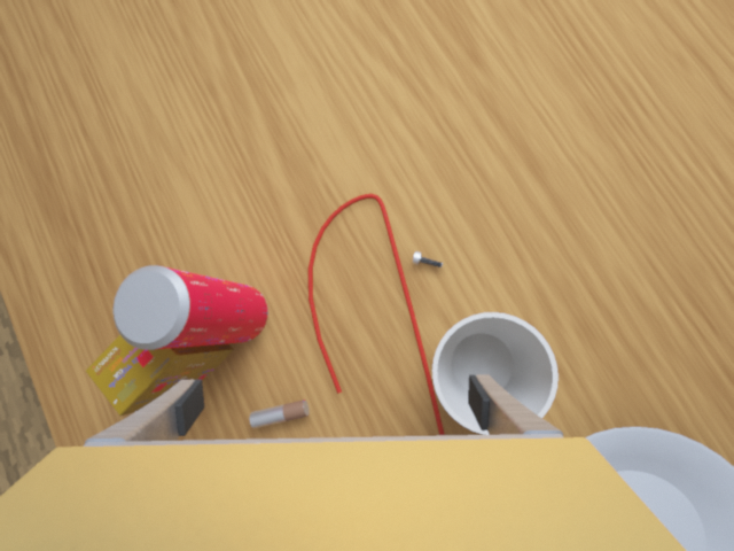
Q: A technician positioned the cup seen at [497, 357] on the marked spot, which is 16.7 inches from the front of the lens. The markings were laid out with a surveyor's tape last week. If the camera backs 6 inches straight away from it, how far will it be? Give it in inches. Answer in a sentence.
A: That would be 22.7 inches.
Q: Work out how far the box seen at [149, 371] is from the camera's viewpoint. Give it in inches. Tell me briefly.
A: Depth: 14.8 inches.
